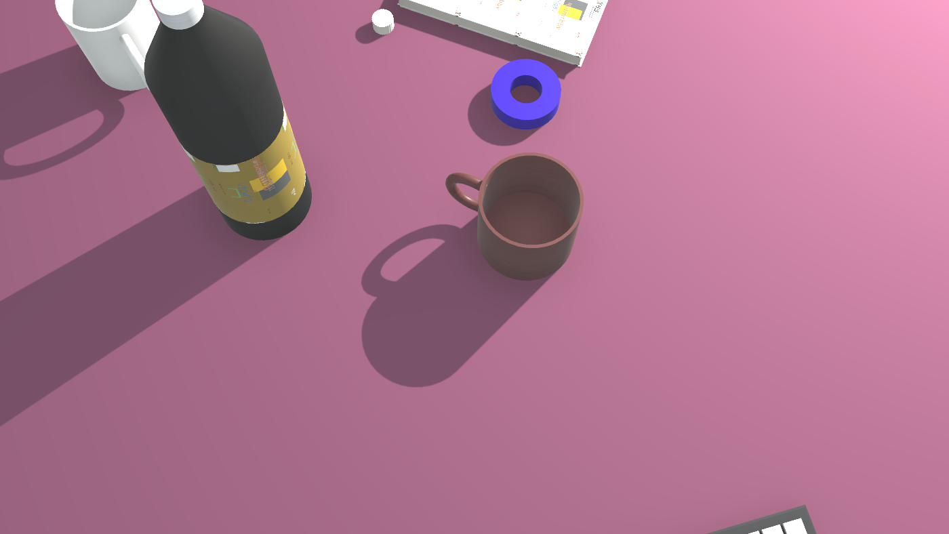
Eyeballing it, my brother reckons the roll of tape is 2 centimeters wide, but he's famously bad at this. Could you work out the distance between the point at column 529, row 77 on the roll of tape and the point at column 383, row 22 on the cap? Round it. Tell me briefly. Estimated: 16 centimeters.
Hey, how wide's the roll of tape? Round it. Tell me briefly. I'd put it at 7 centimeters.
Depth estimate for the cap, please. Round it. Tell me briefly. Roughly 98 centimeters.
